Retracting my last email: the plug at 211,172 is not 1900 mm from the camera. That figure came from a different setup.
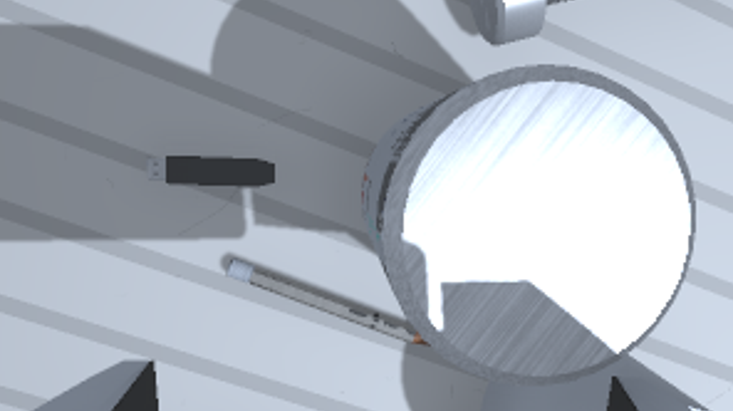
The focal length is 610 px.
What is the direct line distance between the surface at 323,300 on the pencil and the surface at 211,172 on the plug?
64 mm
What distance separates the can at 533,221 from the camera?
131 mm
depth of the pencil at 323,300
235 mm
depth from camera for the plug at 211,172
230 mm
